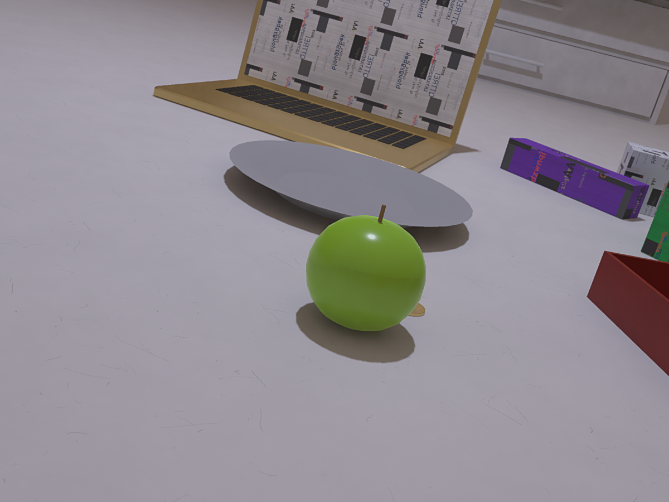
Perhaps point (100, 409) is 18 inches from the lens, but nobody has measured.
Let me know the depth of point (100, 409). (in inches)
13 inches
